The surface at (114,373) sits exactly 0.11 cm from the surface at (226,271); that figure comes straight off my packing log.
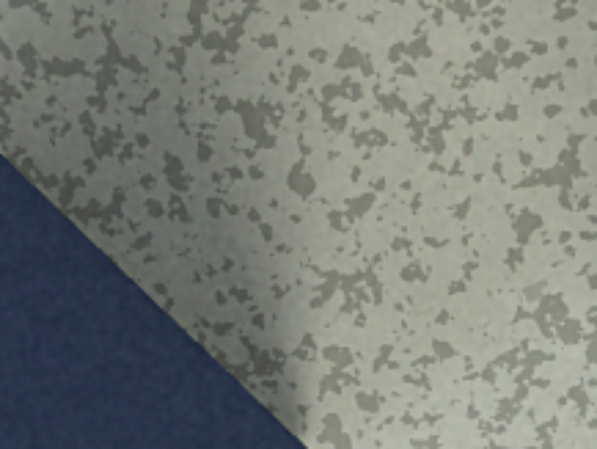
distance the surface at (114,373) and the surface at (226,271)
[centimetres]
Roughly 1.9 cm. The 0.11 cm figure must have the wrong number or unit.
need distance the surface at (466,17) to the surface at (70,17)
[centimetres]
That's roughly 2.8 cm.
